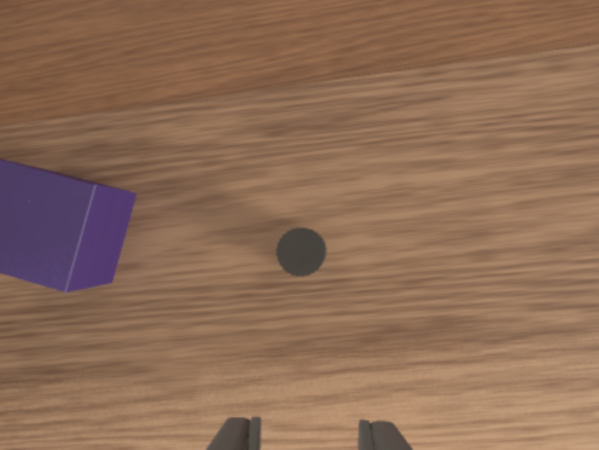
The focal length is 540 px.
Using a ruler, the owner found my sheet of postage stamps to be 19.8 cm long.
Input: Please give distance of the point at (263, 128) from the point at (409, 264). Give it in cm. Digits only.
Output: 9.1
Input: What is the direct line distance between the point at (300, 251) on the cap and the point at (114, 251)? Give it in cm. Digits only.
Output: 8.9
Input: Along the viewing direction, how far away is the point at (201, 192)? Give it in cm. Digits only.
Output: 25.3
